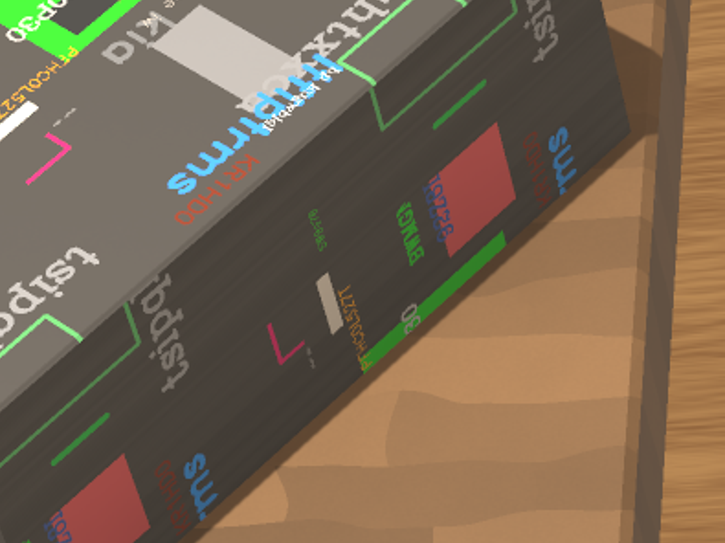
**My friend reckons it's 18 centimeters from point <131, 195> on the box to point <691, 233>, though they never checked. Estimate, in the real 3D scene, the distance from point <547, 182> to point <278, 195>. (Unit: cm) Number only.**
7

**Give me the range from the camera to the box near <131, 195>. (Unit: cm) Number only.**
84

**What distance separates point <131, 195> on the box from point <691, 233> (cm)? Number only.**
107

